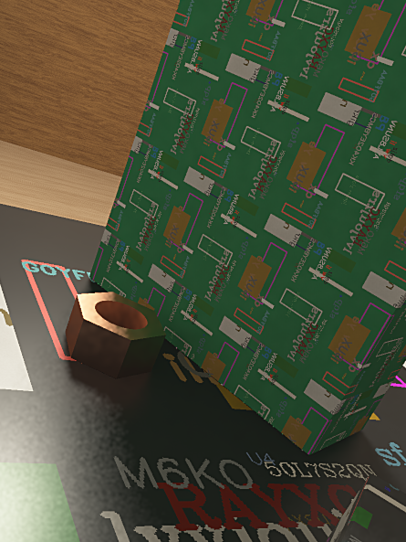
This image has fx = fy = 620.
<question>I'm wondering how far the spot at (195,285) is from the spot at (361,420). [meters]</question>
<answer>0.103m</answer>
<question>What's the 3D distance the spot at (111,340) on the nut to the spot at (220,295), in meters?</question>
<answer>0.061m</answer>
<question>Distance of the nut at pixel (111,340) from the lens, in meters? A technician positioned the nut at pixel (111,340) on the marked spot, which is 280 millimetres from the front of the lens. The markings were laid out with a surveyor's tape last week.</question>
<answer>0.28m</answer>
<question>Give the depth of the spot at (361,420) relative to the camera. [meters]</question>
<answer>0.322m</answer>
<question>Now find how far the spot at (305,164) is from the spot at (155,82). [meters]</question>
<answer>0.103m</answer>
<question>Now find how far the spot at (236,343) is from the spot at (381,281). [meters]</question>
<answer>0.08m</answer>
